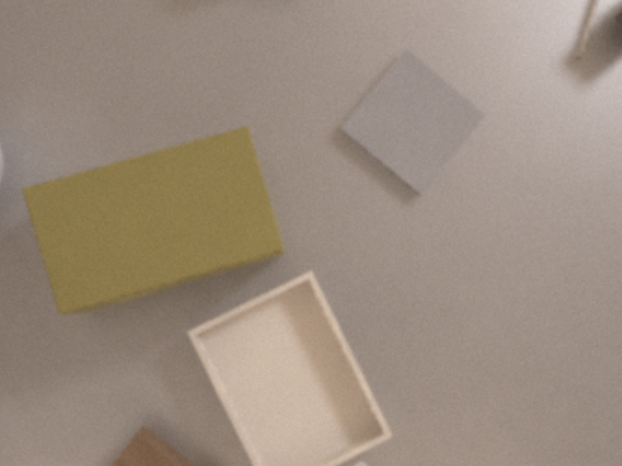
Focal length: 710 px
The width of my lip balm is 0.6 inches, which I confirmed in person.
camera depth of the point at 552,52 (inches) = 15
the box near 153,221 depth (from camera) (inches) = 12.3
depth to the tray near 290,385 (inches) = 13.9
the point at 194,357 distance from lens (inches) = 14
